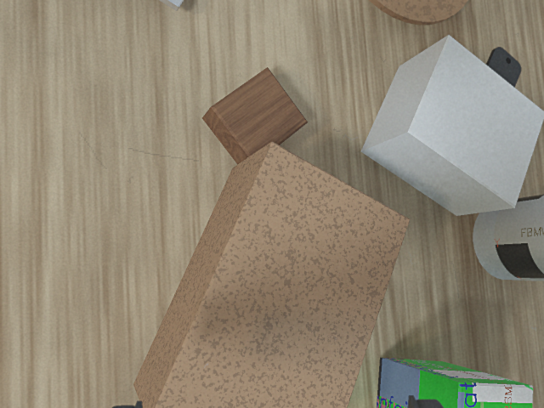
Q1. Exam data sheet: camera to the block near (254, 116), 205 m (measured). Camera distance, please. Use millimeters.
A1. That 205 m doesn't fit this picture. I'd estimate 205 millimeters.

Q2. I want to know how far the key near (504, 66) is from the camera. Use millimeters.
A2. 287 millimeters.

